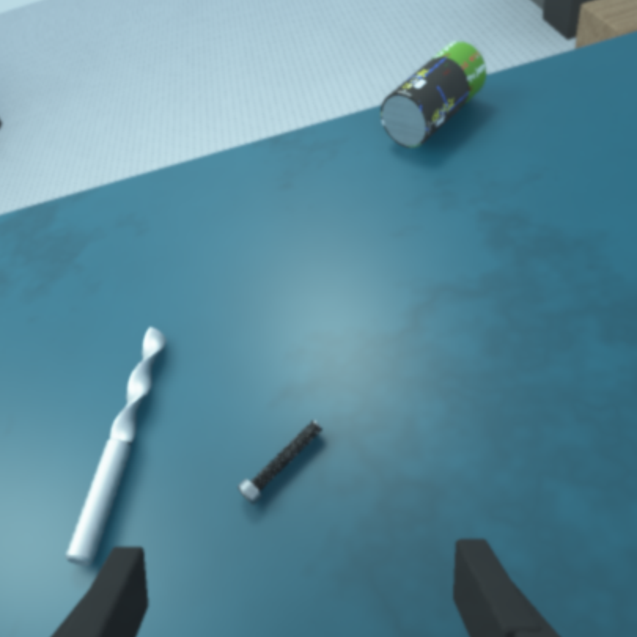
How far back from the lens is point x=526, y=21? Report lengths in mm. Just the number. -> 2196
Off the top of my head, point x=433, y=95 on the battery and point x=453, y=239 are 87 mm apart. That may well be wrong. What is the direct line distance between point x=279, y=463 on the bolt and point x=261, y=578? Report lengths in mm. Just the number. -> 40
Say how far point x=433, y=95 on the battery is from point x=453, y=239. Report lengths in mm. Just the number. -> 94
